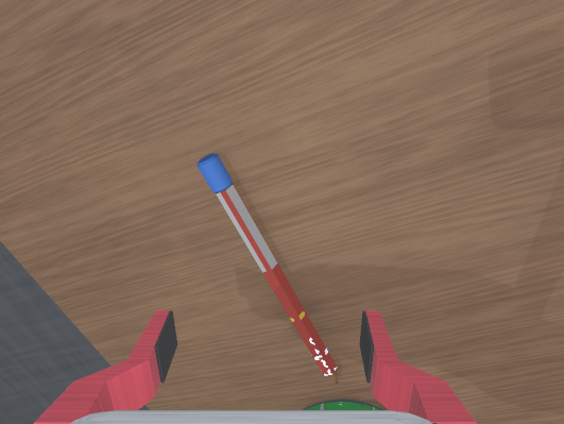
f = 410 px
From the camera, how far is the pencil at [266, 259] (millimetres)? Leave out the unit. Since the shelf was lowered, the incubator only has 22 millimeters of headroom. 189
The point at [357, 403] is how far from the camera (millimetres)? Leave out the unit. 237
